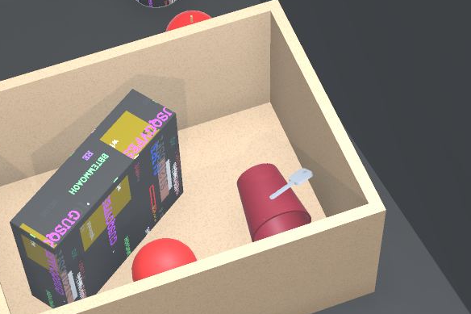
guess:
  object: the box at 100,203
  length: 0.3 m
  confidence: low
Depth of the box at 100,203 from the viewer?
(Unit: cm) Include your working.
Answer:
True span ≈ 23.5 cm
Endpoints: (28, 283), (176, 123)
Span in the image = sqrt((176 - 28)^2 + (283 - 123)^2) = 218 px
Focal length ≈ 1350 px
Distance = focal length * true span / span in the image = 1350 * 23.5 / 218 = 145.5 cm
